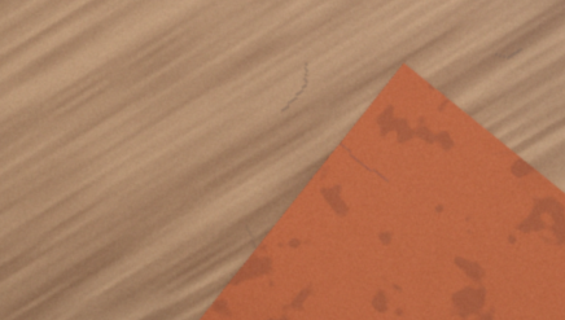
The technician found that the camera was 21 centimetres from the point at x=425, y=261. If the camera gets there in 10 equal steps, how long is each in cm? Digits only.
2.1
